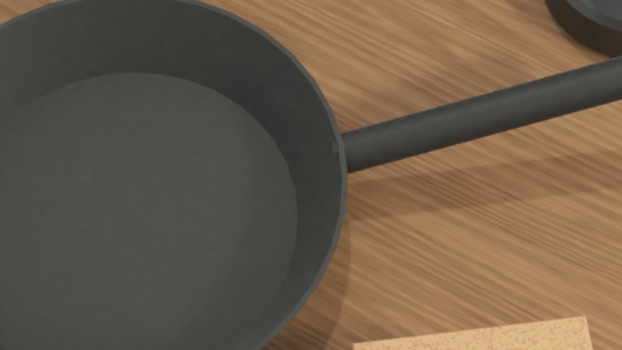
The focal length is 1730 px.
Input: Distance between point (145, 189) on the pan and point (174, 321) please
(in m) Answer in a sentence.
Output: The direct distance between point (145, 189) on the pan and point (174, 321) works out to 0.08 metres.
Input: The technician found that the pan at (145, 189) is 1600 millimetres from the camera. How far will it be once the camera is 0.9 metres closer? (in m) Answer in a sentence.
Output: That comes to 0.7 metres.
